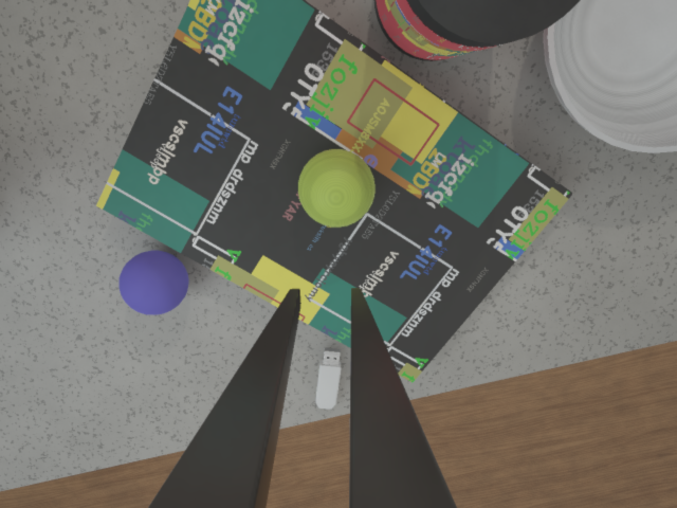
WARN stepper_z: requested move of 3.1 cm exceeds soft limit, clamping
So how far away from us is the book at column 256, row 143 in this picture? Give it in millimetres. 259 millimetres.
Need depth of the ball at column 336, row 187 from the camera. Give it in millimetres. 225 millimetres.
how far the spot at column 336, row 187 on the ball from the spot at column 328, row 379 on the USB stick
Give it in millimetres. 170 millimetres.
